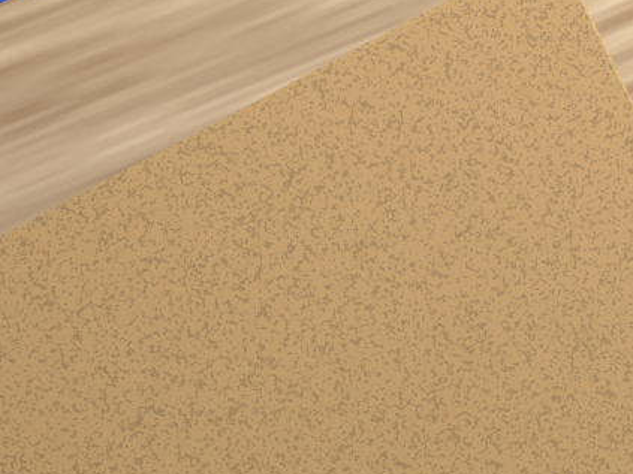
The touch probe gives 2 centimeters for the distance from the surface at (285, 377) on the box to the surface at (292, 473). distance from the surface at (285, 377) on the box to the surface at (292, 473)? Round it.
2 centimeters

